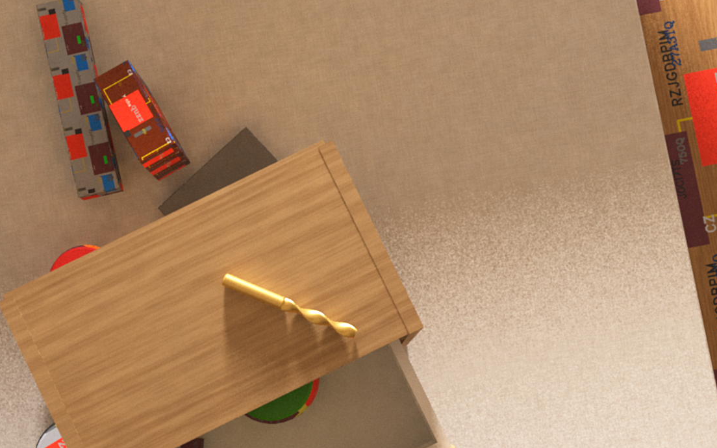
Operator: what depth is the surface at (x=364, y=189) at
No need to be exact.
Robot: Approximately 2.2 m.
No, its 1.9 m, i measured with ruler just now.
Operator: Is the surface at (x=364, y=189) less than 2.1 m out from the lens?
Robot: Yes.
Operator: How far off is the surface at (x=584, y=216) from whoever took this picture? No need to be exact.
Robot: Approximately 1.9 m.
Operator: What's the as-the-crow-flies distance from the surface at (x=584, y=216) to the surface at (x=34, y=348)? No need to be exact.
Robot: Approximately 0.7 m.
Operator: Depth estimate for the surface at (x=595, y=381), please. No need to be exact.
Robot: Approximately 1.9 m.
